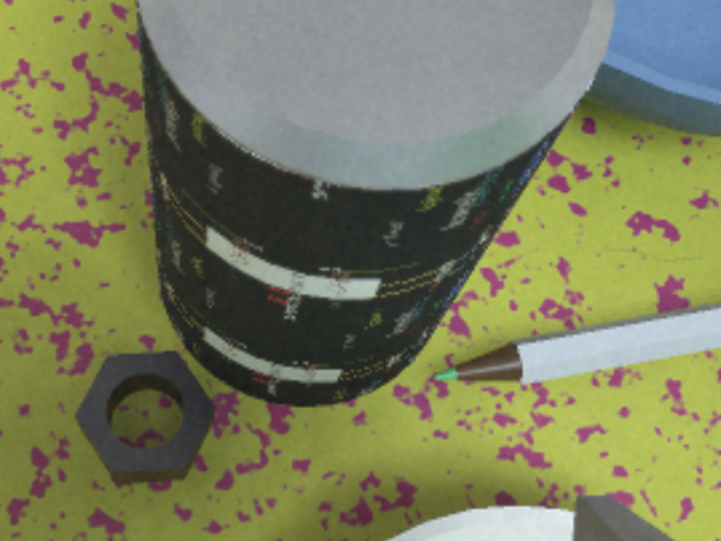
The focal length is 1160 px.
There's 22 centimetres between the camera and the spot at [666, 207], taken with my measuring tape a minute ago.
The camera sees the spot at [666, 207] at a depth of 22 centimetres.
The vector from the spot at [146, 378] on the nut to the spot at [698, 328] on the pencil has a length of 9.4 centimetres.
